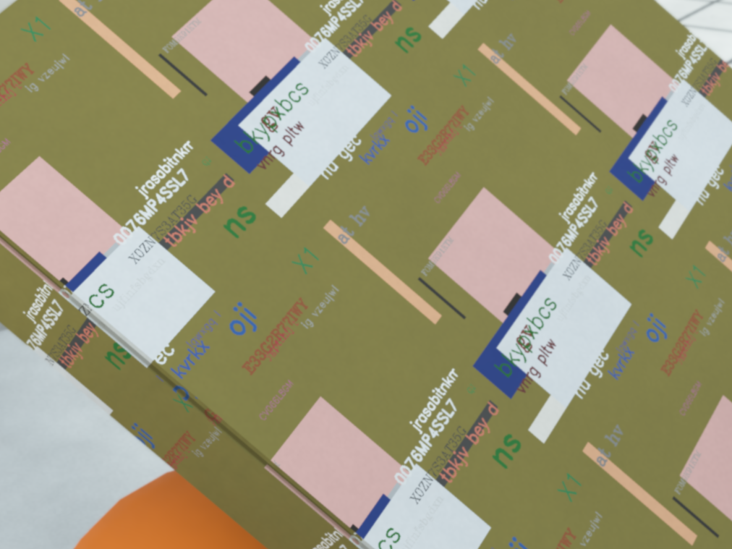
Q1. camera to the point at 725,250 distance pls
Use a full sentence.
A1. The distance between the lens and the point at 725,250 is 11.5 inches.

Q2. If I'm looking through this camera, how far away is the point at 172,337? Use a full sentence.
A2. The camera is separated from the point at 172,337 by 9.2 inches.

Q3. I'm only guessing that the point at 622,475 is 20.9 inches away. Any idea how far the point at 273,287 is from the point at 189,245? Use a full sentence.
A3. In the real scene, the point at 273,287 and the point at 189,245 are separated by 0.6 inches, point to point.

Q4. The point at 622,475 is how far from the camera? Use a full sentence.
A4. The camera is separated from the point at 622,475 by 10.2 inches.

